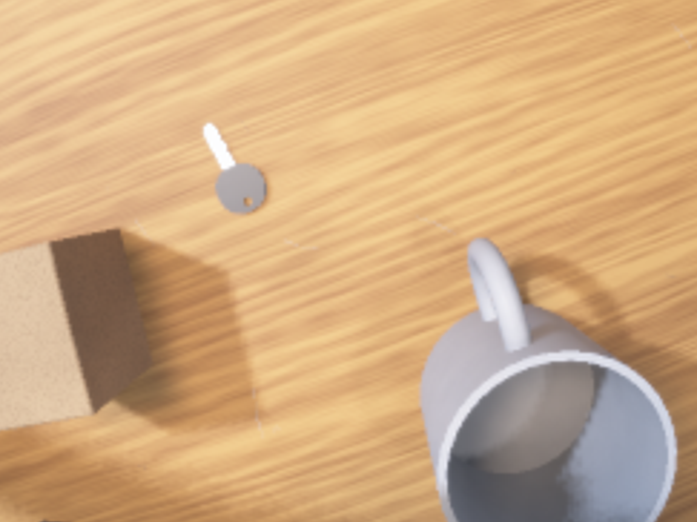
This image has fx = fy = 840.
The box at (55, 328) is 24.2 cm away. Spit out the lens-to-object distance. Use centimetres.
24.2
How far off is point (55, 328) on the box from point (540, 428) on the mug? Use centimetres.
18.1
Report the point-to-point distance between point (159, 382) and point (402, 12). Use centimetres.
16.9
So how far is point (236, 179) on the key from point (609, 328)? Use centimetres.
15.2
